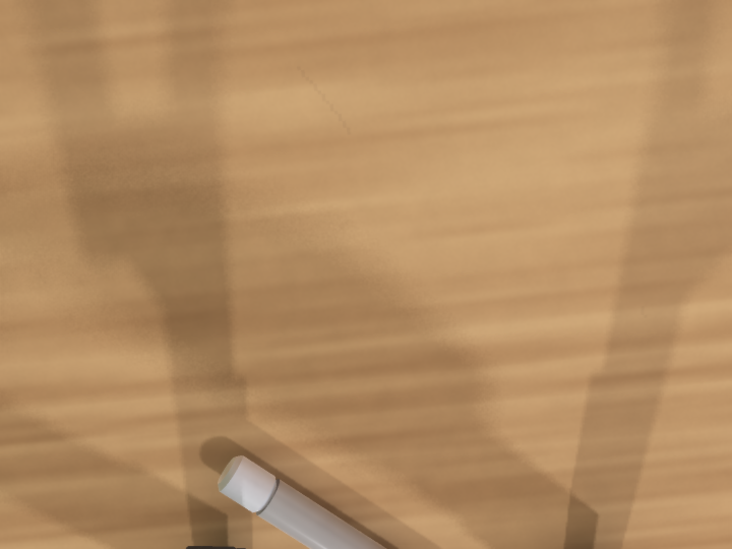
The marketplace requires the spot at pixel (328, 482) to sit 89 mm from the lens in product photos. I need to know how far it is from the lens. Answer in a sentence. The spot at pixel (328, 482) sits about 119 mm away.
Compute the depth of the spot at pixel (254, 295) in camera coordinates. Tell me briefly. Close to 109 mm.
